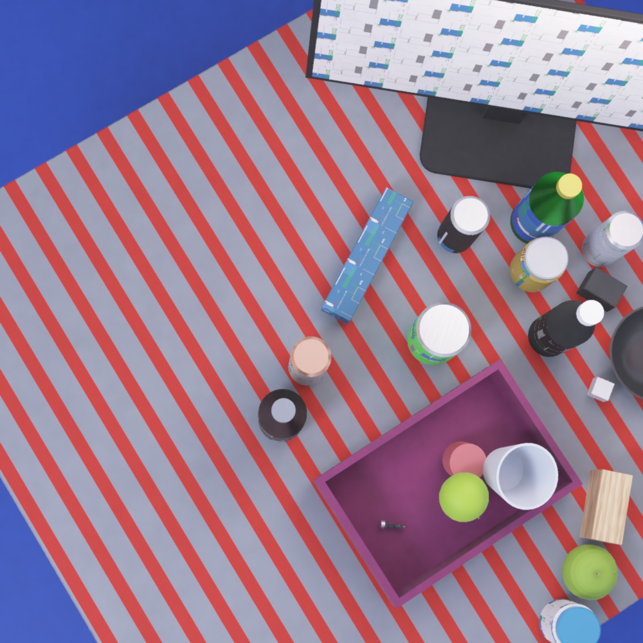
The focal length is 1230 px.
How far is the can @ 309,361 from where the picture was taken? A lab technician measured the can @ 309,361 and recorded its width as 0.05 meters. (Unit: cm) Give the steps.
True span ≈ 5.0 cm (from the question)
Opposite edges: (291, 352), (326, 369)
Apparent span = sqrt((326 - 291)^2 + (369 - 352)^2) = 39 px
Distance = focal length * true span / apparent span = 1230 * 5.0 / 39 = 157.7 cm
